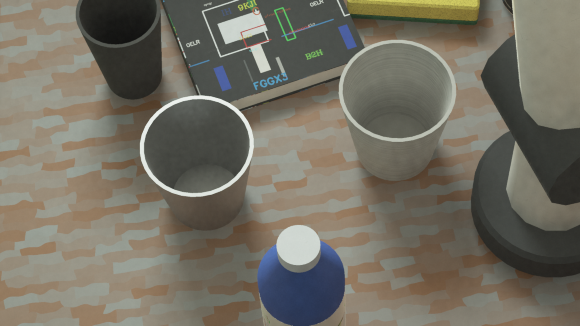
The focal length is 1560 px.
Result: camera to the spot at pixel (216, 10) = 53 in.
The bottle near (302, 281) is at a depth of 42.6 in.
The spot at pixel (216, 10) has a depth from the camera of 53 in.
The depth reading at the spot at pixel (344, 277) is 43.8 in.
